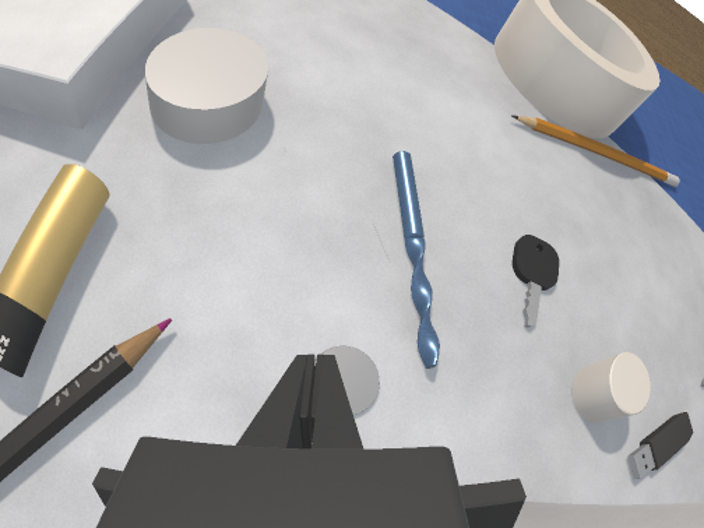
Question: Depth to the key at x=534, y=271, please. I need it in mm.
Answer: 177 mm

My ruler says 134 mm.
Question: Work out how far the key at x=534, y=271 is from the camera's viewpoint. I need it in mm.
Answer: 134 mm

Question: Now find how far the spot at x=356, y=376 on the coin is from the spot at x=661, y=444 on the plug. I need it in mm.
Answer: 110 mm

